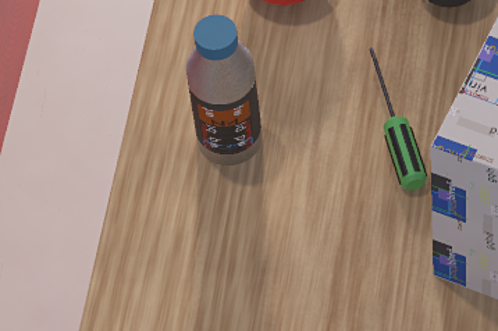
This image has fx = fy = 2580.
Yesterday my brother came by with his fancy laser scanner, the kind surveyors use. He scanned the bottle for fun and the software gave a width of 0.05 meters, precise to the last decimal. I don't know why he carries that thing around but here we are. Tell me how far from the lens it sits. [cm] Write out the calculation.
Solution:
Actual span ≈ 5.0 cm (from the question)
Endpoints: (189, 94), (257, 85)
Span in pixels = sqrt((257 - 189)^2 + (94 - 85)^2) = 69 px
Depth = focal length * actual span / span in pixels = 2580 * 5.0 / 69 = 187.0 cm
